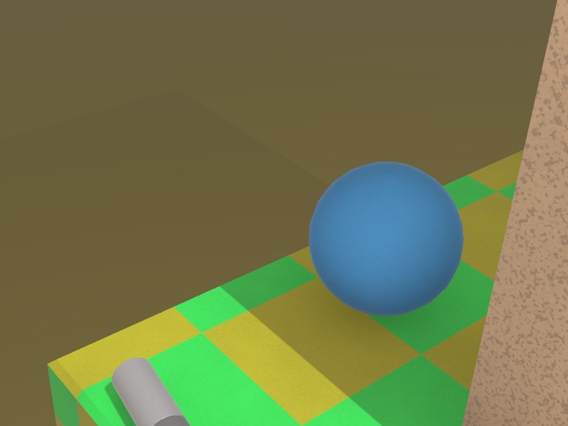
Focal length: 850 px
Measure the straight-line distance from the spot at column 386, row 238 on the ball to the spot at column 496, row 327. About 0.046m, straight-line.
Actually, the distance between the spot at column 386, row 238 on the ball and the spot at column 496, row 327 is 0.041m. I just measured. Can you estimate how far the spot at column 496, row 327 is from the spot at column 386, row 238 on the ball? I get 0.041m.
